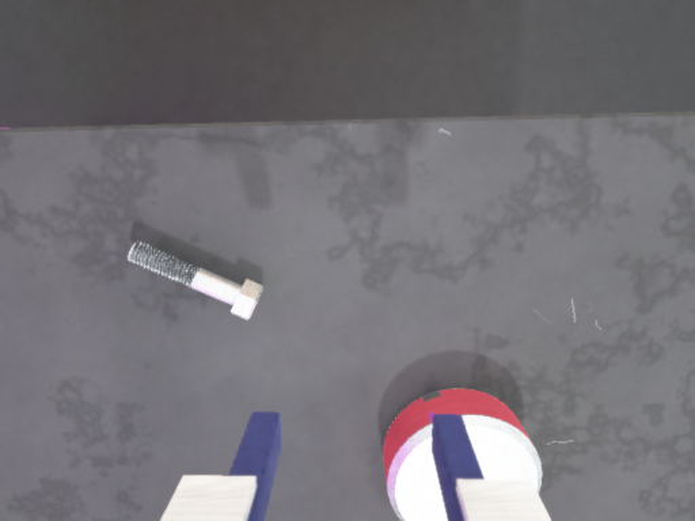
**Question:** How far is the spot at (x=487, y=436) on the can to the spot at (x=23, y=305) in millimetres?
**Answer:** 261 mm.

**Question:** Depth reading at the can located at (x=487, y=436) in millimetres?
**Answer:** 244 mm.

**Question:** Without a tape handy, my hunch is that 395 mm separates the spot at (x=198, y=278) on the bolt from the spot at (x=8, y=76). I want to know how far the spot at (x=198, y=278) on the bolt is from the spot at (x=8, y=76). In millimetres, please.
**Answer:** 902 mm.

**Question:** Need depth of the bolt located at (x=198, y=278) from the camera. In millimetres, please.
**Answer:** 240 mm.

